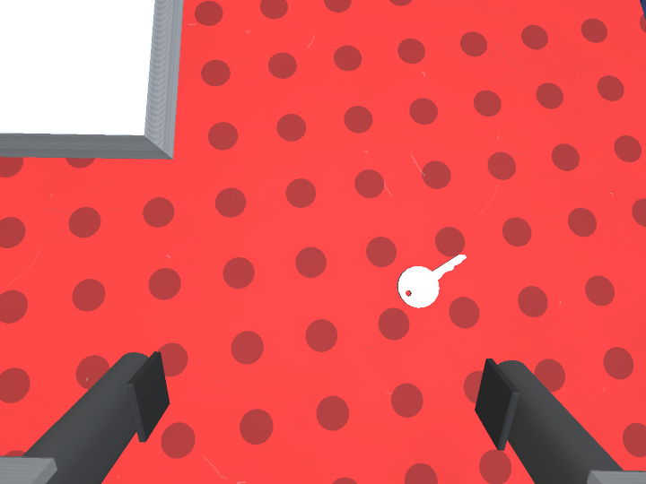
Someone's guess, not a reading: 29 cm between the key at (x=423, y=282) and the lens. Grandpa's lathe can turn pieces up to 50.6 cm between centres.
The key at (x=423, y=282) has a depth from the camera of 18.2 cm.
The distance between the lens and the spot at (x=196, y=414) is 17.1 cm.
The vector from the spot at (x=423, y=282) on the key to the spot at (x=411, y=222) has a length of 4 cm.
